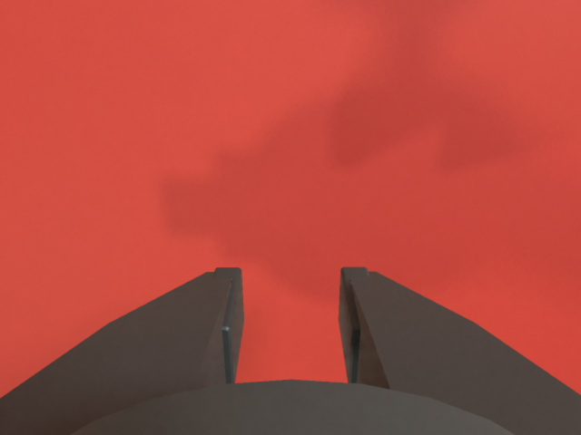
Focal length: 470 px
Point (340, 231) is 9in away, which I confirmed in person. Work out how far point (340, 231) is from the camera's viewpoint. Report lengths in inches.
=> 9in
